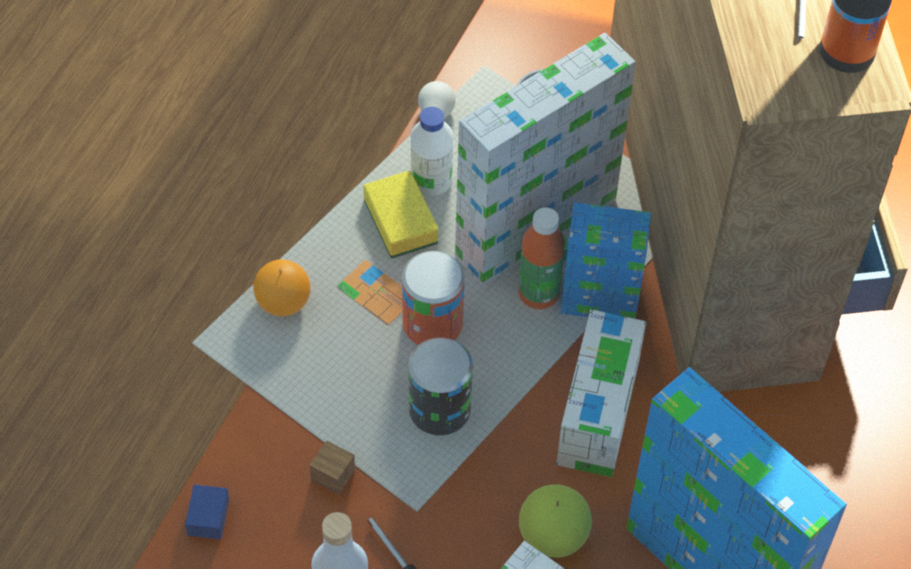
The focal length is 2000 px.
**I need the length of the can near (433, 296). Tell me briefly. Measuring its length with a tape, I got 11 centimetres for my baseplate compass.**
Somewhere around 11 centimetres.

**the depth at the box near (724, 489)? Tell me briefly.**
The camera is 205 centimetres from the box near (724, 489).

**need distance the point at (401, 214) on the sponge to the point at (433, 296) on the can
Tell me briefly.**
It comes to 19 centimetres.

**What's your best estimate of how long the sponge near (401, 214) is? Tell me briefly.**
Looks like 11 centimetres.

